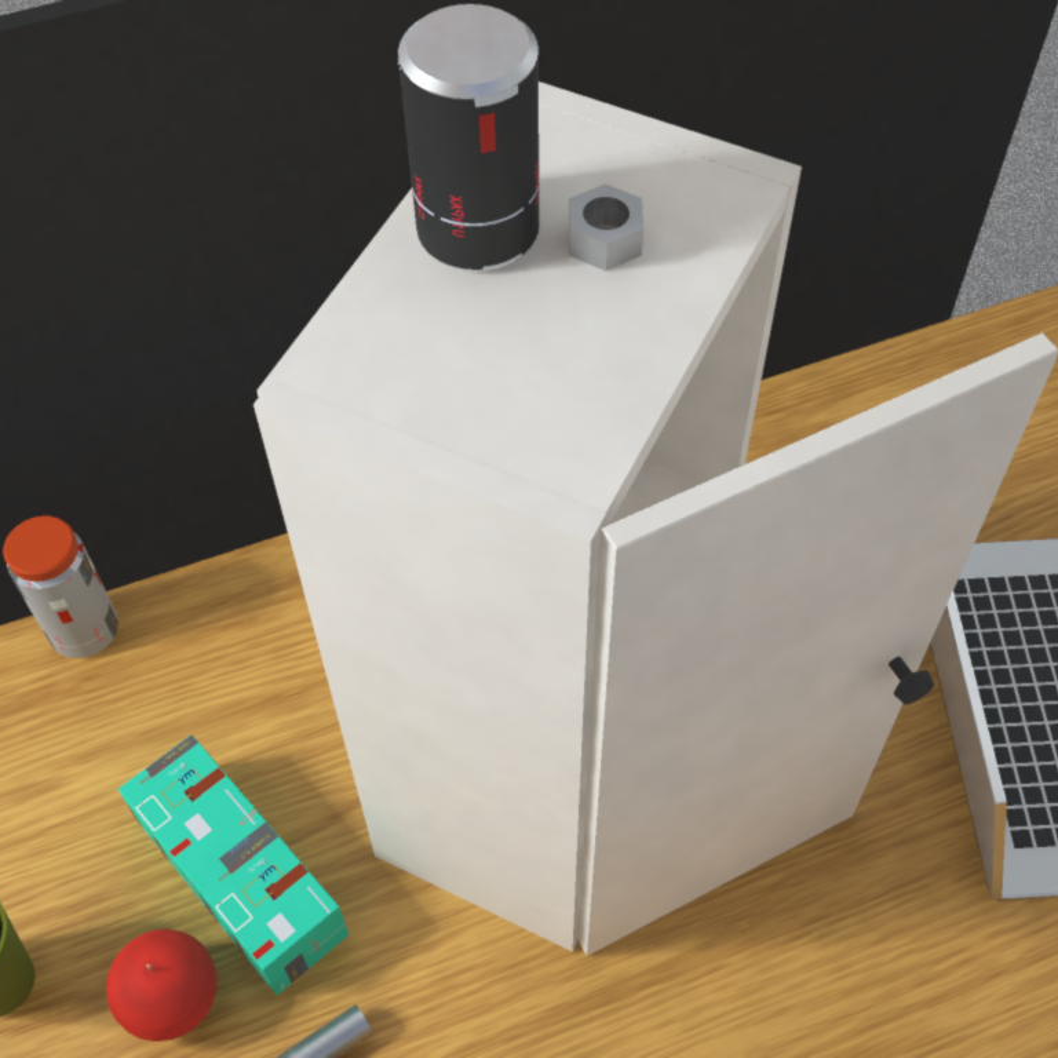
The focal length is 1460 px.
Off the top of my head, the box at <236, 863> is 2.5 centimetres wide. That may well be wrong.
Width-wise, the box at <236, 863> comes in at 7.6 centimetres.
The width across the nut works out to 3.8 centimetres.
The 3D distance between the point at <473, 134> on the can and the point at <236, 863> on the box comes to 68 centimetres.
